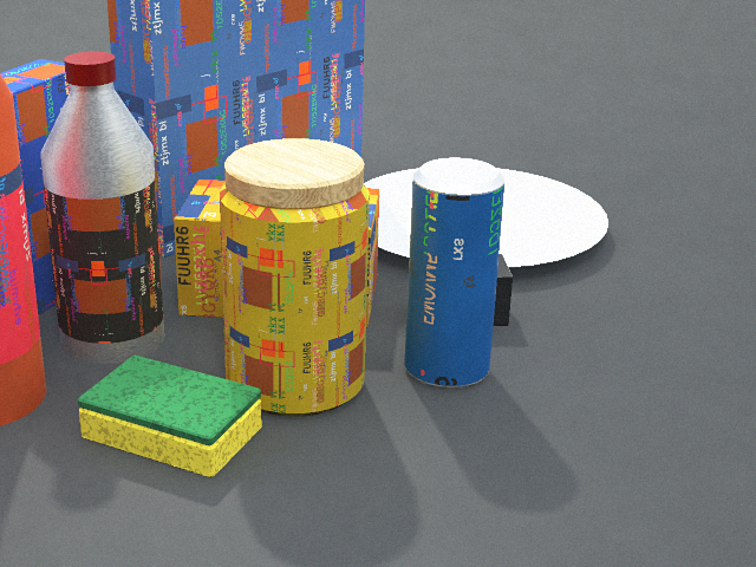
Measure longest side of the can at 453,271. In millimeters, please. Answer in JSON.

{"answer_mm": 139}

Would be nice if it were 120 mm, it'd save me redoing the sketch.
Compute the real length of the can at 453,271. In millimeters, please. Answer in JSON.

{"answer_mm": 139}

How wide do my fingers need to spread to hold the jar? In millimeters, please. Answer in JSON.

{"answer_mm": 82}

